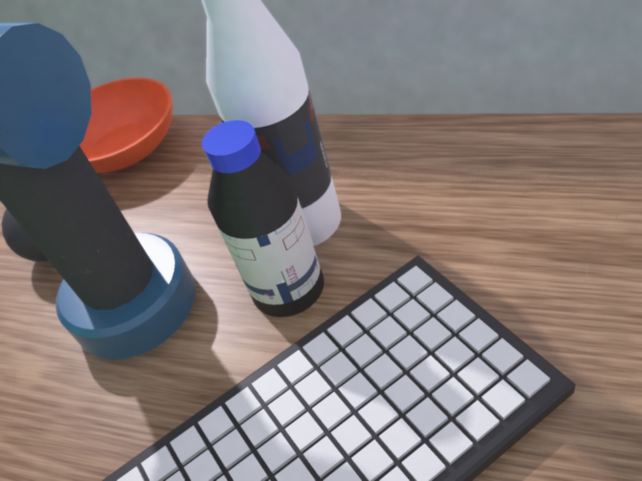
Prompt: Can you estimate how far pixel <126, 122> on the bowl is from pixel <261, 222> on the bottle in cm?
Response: About 32.1 centimeters

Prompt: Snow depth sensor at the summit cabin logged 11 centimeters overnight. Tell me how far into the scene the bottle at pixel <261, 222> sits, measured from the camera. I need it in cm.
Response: About 36.4 centimeters

